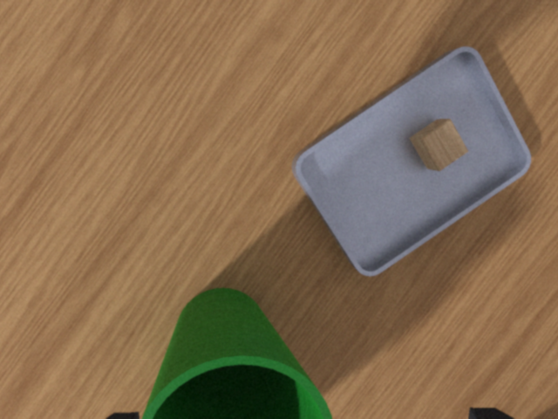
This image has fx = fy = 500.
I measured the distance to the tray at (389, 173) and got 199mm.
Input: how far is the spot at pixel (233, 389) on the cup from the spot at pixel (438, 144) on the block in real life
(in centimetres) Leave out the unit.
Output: 12
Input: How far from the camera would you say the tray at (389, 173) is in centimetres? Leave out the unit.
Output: 19.9
